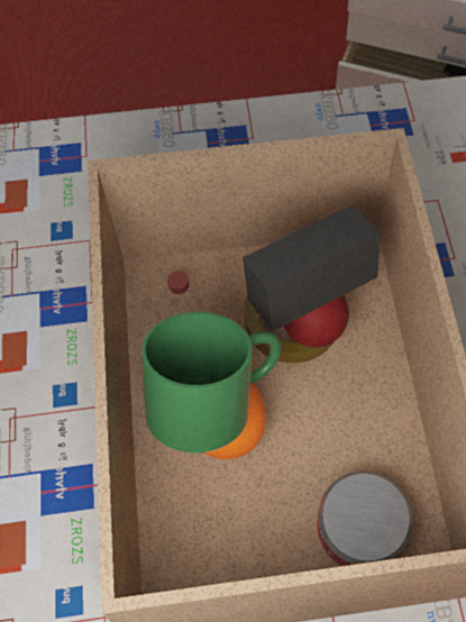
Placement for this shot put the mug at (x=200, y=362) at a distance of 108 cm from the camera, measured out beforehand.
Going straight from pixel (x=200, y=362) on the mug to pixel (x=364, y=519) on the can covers 28 cm.
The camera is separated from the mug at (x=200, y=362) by 108 cm.
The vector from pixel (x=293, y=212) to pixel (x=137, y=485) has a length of 43.9 cm.
